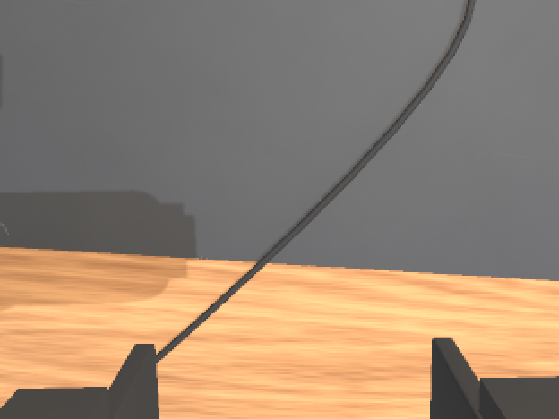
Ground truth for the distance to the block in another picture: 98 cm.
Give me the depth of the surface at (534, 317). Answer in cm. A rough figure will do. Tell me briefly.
It's 34 cm away.
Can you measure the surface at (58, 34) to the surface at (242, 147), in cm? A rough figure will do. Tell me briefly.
Roughly 9 cm in a straight line.
